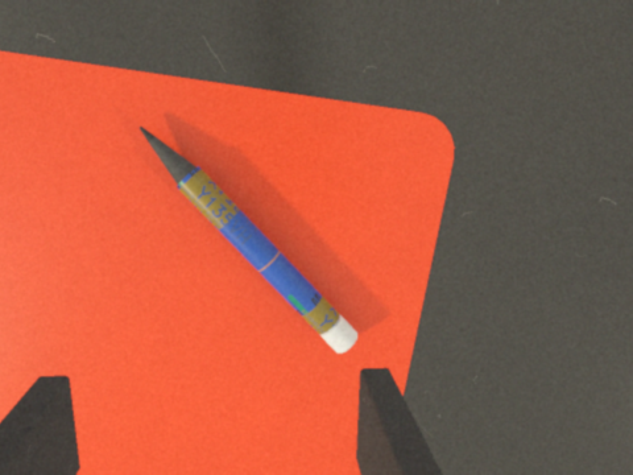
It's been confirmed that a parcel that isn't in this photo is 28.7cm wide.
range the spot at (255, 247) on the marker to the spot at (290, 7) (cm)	10.2
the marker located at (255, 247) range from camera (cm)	20.7
